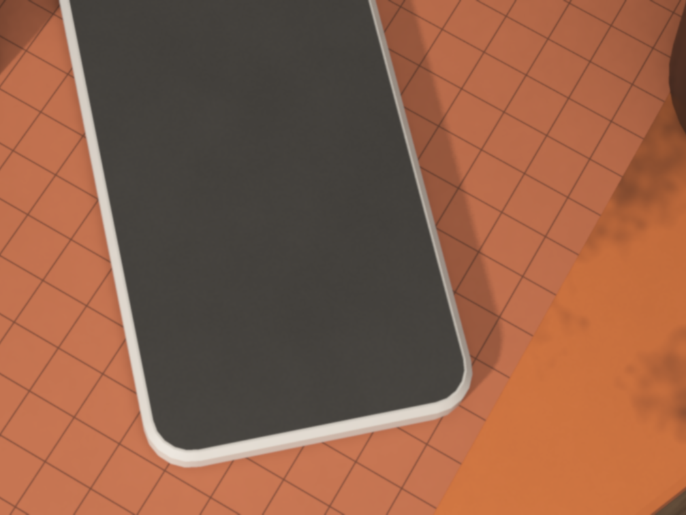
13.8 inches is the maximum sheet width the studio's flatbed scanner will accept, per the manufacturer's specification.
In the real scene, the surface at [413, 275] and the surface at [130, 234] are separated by 2.5 inches, point to point.
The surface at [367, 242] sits 15.6 inches from the camera.
